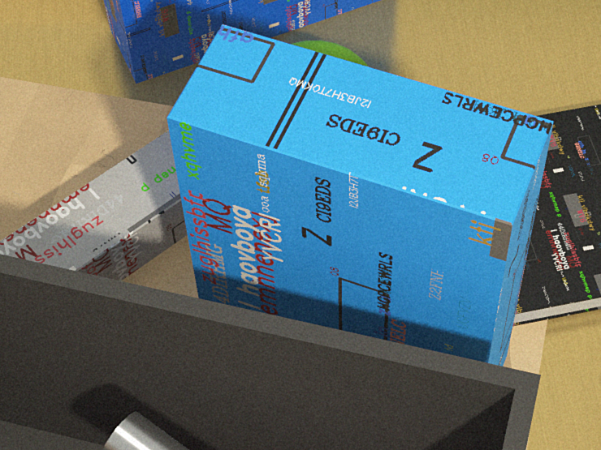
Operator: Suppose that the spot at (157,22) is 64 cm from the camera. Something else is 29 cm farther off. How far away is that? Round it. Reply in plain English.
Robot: Going by the figure you gave, it's 93 cm.
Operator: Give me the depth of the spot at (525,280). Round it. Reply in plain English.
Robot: Depth: 58 cm.
